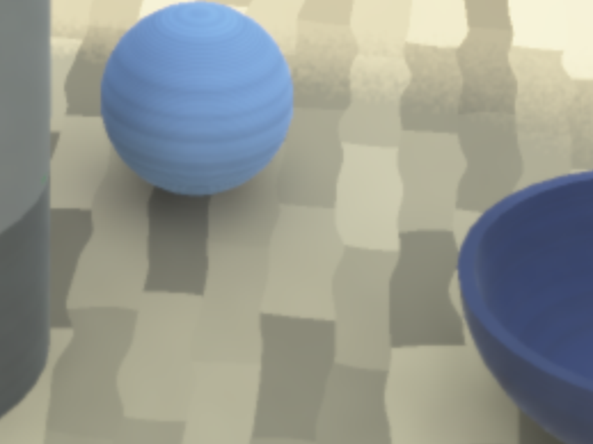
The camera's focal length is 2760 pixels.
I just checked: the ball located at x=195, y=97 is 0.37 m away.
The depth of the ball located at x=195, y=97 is 0.37 m.
